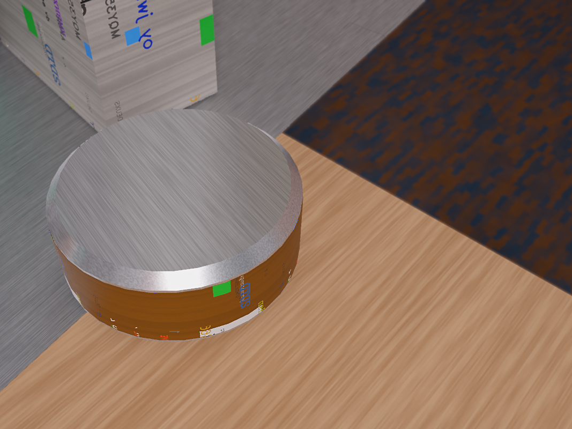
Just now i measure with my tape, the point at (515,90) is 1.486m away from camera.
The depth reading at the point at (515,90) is 1.486m.
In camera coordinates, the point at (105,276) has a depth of 0.156m.
